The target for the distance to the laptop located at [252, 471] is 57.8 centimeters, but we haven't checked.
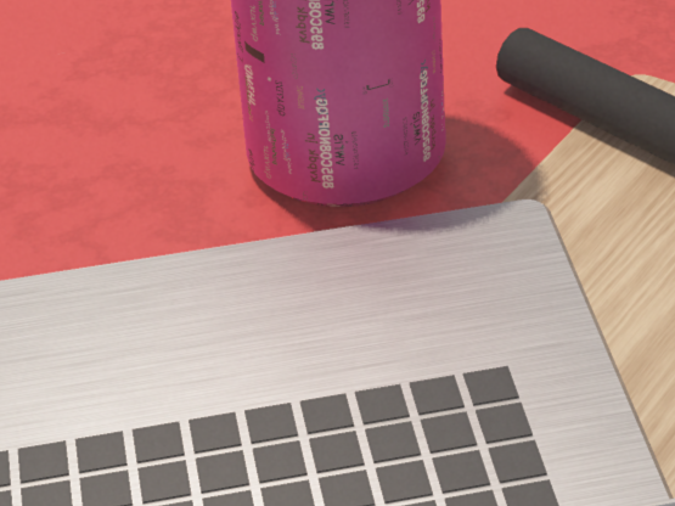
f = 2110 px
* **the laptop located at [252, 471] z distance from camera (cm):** 70
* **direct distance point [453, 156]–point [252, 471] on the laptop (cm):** 20.2
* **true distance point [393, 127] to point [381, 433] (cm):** 14.5
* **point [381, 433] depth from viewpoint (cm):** 70.9
